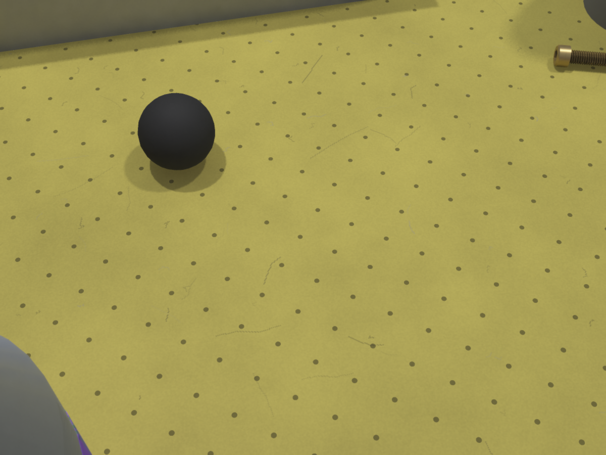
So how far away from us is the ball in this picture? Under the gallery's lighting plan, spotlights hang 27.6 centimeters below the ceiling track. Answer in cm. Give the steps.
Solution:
Physical size ≈ 2.8 cm
Edge pixels: (148, 104), (203, 159)
Size in pixels = √((203 - 148)² + (159 - 104)²) = 78 px
Focal length ≈ 770 px
Depth = focal length × physical size / size in pixels = 770 × 2.8 / 78 = 27.6 cm
